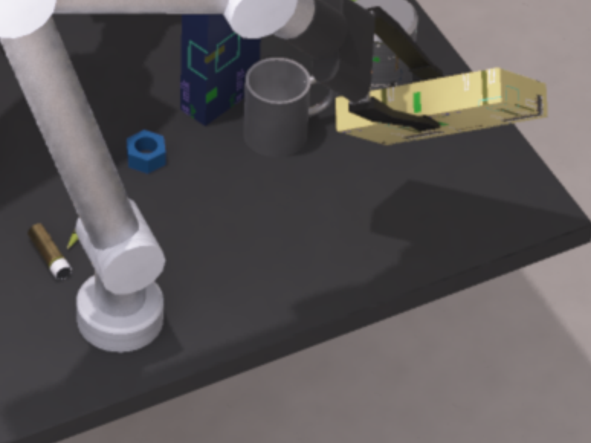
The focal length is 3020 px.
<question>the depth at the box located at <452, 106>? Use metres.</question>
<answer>2.9 metres</answer>
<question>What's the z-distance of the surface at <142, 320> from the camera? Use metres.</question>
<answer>2.9 metres</answer>
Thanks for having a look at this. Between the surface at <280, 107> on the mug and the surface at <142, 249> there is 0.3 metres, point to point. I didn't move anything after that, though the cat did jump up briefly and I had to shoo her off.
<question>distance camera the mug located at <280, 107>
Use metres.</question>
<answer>3.1 metres</answer>
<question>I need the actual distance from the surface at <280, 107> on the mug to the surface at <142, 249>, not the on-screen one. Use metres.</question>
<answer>0.3 metres</answer>
